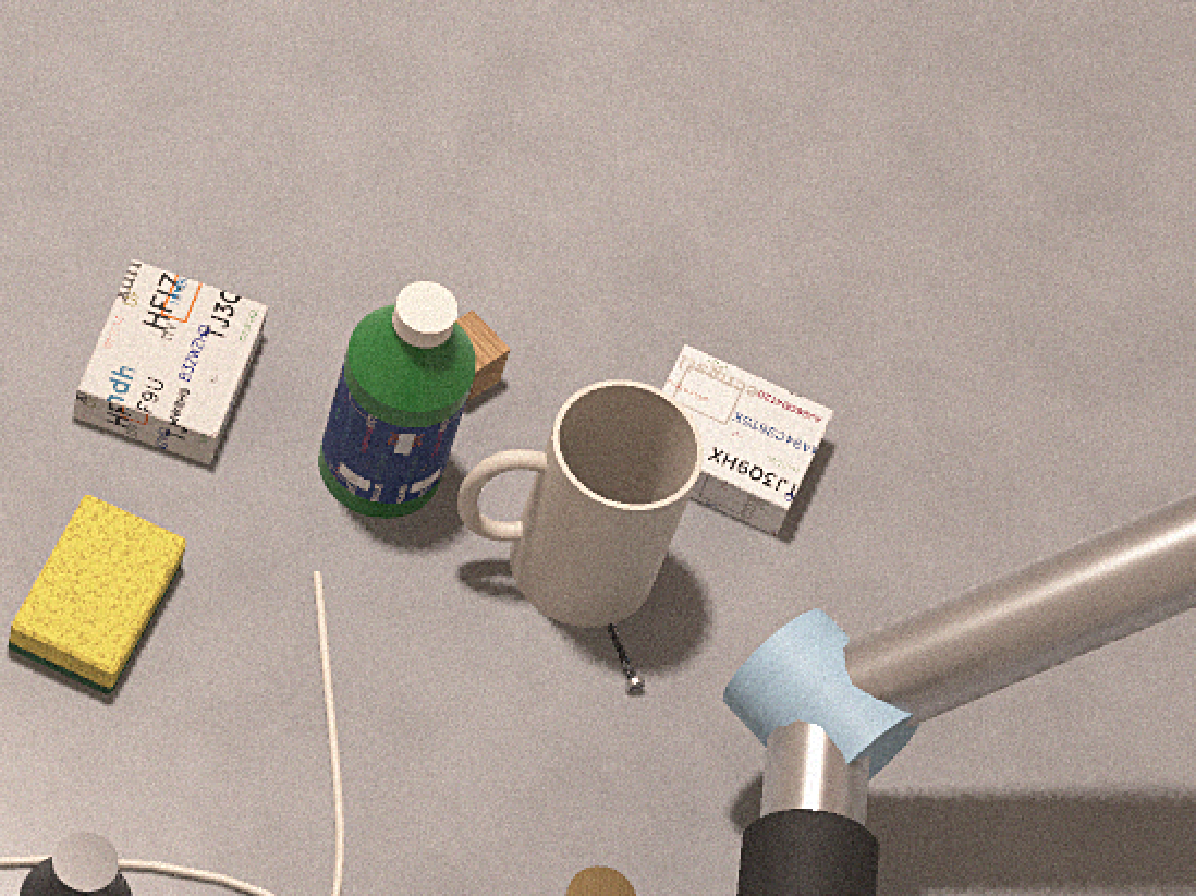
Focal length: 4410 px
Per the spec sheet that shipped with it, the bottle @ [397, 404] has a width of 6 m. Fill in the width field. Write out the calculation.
6 m can't be right, so I'll go by the picture.
Depth ≈ 217.4 cm
Edges: (339, 380), (459, 418)
Size in the image = √((459 − 339)² + (418 − 380)²) = 126 px
Physical size = depth × size in the image ÷ focal length = 217.4 × 126 ÷ 4410 = 6.2 cm
